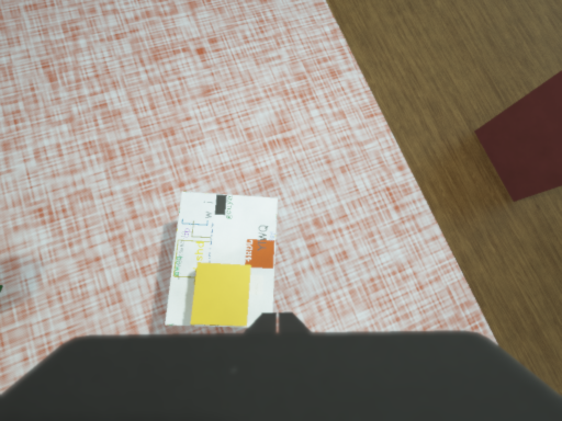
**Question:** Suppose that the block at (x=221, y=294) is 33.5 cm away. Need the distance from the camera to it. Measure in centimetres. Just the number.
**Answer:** 33.5

